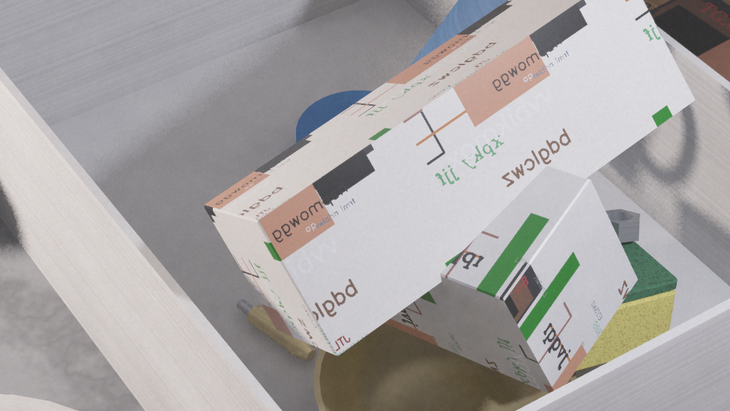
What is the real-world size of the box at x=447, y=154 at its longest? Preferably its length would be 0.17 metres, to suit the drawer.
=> About 0.216 metres.
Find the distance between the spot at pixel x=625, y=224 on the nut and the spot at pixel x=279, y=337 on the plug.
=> It's about 0.182 metres.
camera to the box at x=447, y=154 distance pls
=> The box at x=447, y=154 sits about 0.816 metres away.
